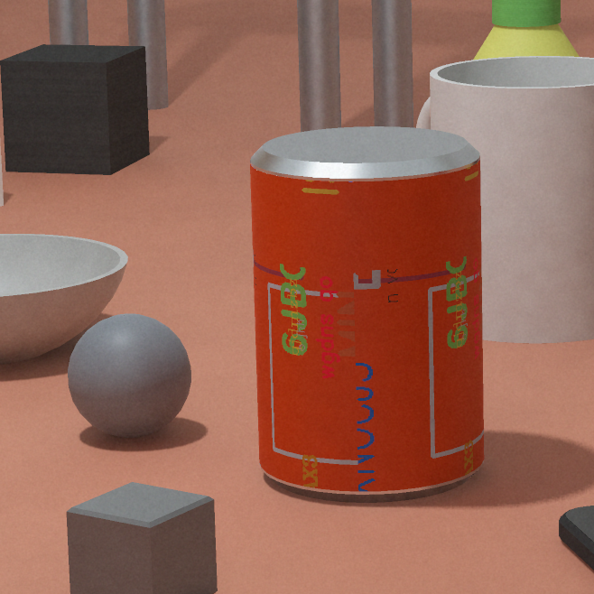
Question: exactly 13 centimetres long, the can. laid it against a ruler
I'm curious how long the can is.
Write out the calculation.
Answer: Actual span ~ 13.0 cm, as given
Answer: 13.0 cm
